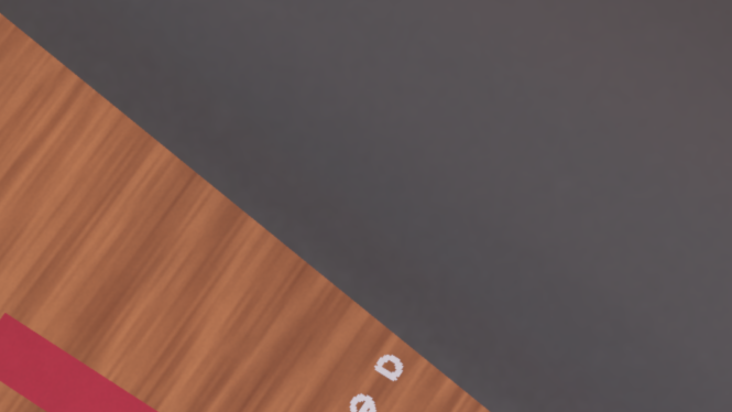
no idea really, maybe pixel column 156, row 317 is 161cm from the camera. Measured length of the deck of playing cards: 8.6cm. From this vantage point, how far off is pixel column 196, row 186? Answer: 46.9cm
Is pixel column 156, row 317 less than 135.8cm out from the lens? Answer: yes
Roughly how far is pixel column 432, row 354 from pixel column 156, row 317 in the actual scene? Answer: 31.4cm
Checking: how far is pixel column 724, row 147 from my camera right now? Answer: 12.2cm
